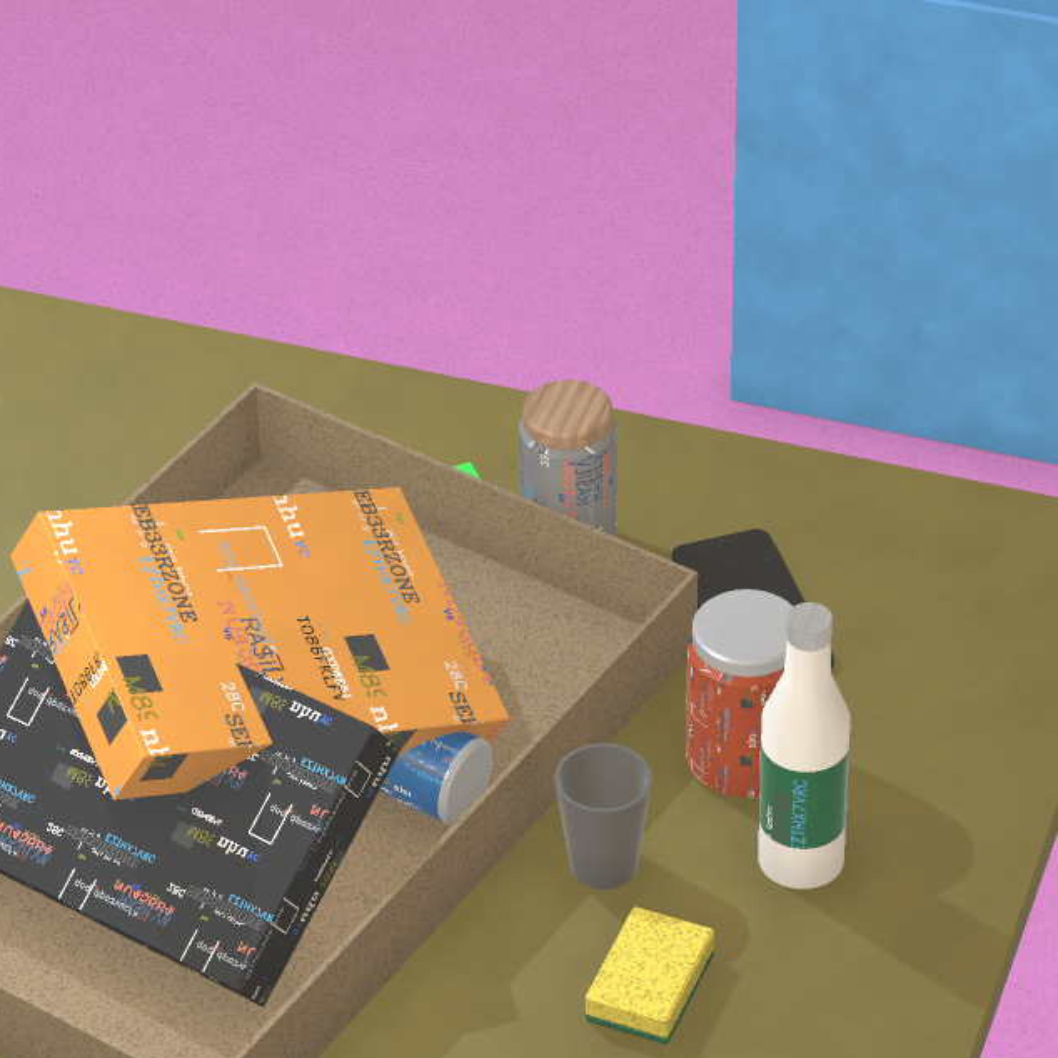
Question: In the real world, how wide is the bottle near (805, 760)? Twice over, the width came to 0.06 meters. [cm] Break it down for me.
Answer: True span ≈ 6.0 cm (from the question)
No estimate is needed, so the answer is 6.0 cm.
